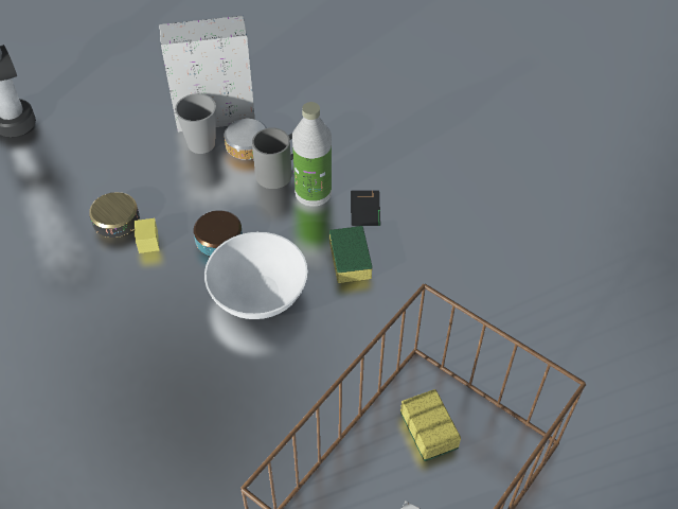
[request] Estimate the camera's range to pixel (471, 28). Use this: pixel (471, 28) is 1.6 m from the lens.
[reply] 1.6 m.
